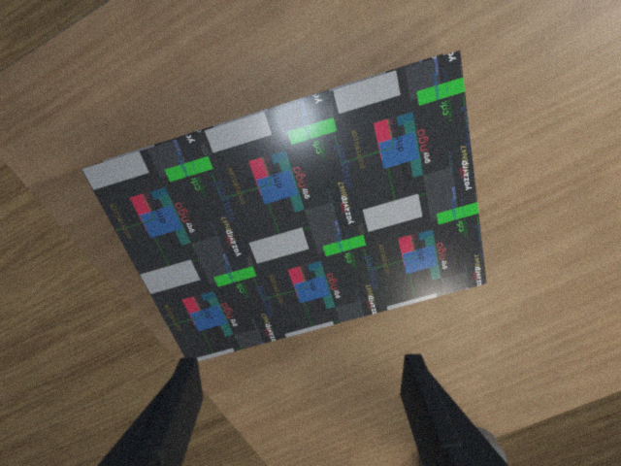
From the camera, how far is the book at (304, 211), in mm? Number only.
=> 252
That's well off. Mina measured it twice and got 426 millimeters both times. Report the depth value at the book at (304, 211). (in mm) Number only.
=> 426
